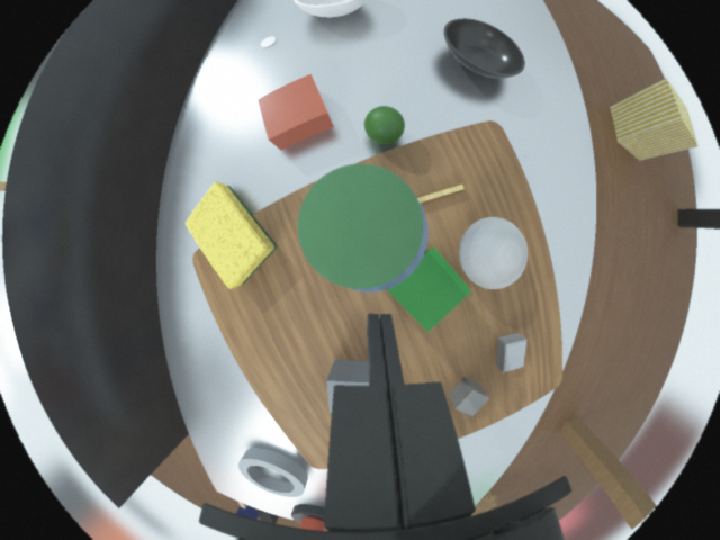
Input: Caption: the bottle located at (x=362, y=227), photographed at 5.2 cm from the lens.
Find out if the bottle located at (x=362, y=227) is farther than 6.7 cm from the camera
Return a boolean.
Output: false
